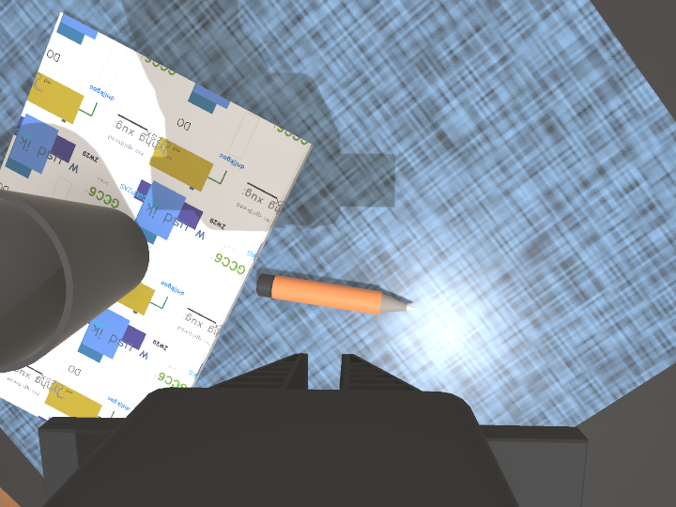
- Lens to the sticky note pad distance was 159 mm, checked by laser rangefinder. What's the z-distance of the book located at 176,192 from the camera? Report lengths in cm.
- I'd estimate 26.8 cm.
